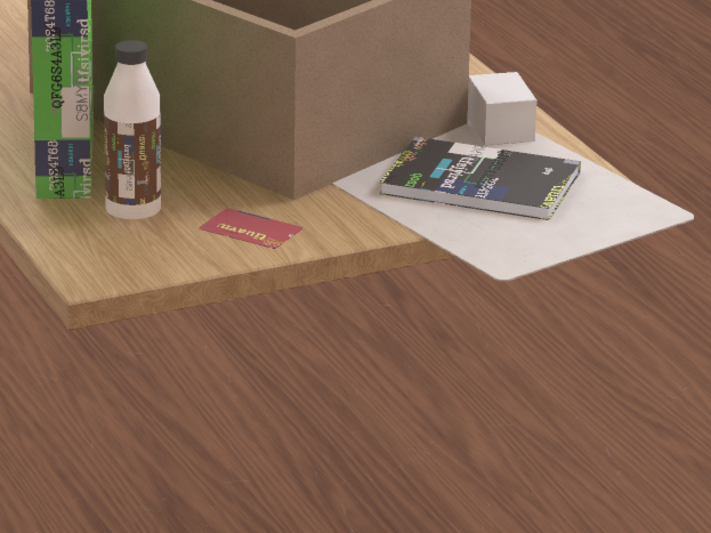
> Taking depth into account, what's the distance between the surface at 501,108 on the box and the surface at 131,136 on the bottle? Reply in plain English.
About 0.41m.
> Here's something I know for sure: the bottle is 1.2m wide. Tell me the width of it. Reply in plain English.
That 1.2m doesn't fit this picture. I'd estimate 0.05m.
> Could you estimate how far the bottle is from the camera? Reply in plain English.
The depth is 3.01m.
